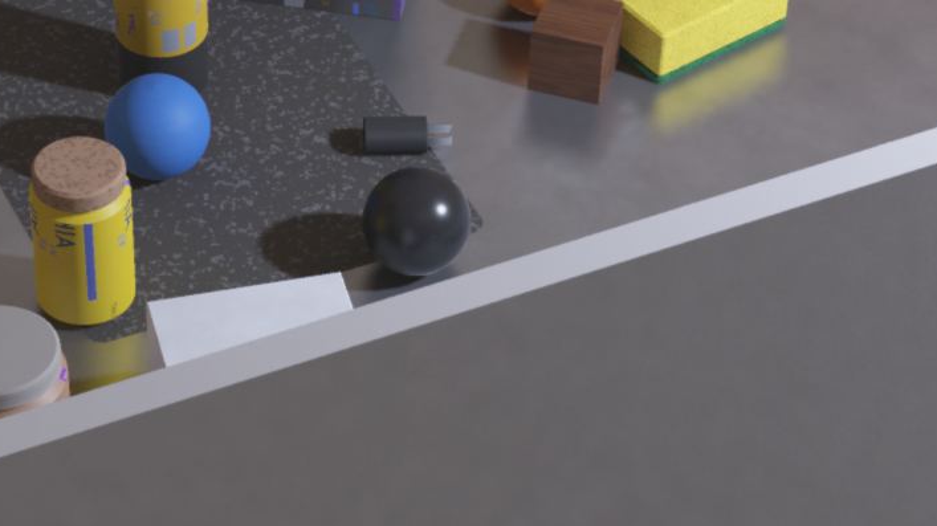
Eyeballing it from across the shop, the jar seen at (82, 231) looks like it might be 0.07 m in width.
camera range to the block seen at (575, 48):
2.14 m
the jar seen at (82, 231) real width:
0.06 m
